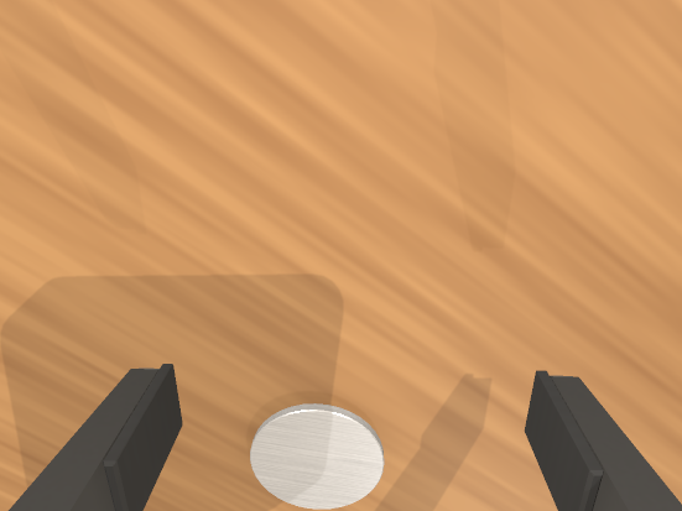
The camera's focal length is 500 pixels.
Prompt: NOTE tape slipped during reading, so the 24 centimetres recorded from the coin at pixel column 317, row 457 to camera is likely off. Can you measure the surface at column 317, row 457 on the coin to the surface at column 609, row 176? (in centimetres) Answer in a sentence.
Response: The 3D distance between the surface at column 317, row 457 on the coin and the surface at column 609, row 176 comes to 6.9 centimetres.

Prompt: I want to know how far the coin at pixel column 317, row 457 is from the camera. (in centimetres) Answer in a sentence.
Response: Relative to the camera, the coin at pixel column 317, row 457 sits at a depth of 9.4 centimetres.

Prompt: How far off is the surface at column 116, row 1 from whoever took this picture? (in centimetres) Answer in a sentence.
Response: The surface at column 116, row 1 has a depth from the camera of 6.6 centimetres.

